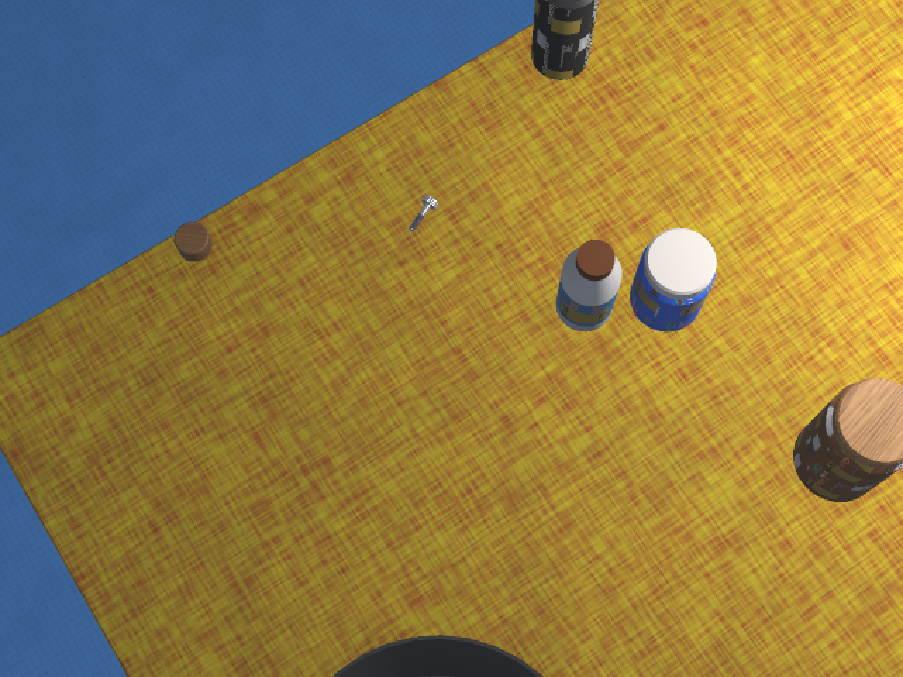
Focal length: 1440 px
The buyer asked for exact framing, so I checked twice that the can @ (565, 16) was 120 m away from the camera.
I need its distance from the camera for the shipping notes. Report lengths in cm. It looks closer to 119.2 centimeters, so I'd double-check that 120 m.
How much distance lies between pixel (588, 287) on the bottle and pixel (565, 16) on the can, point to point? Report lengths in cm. They're about 23 centimeters apart.
